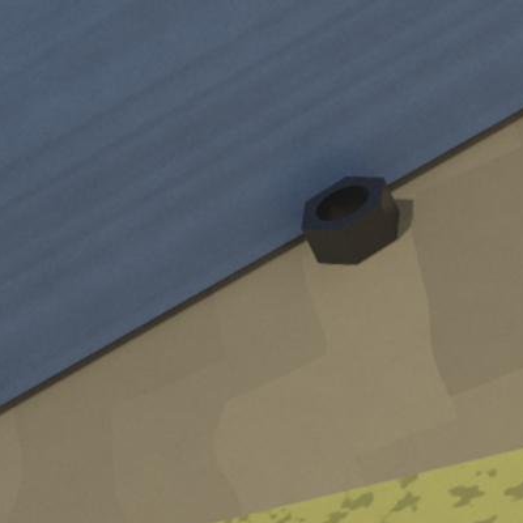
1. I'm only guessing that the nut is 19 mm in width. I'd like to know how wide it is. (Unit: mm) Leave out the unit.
14
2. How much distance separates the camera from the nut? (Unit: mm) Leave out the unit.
487
